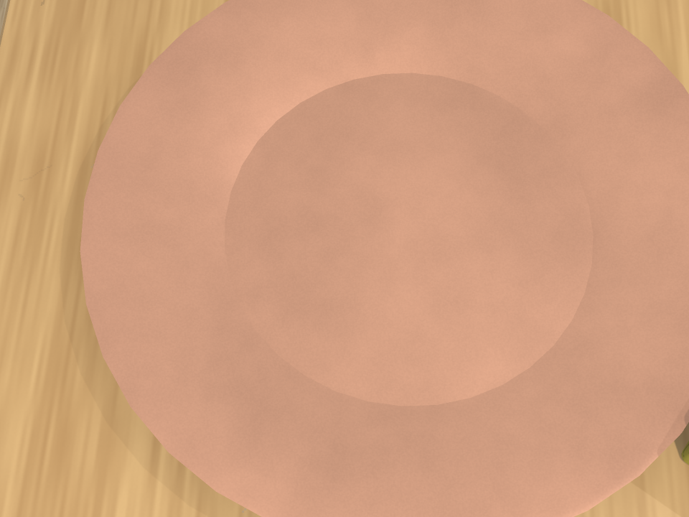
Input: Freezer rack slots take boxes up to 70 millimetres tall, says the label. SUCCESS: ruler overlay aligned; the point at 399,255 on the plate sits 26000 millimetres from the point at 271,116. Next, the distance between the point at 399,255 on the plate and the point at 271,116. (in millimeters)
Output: 26000 millimetres can't be right. It looks like about 83 millimetres.
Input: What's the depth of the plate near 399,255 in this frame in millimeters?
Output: It's roughly 390 millimetres from the lens.
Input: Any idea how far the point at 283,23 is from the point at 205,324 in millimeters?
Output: Looks like 138 millimetres.
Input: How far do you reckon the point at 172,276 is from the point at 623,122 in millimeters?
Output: Close to 192 millimetres.
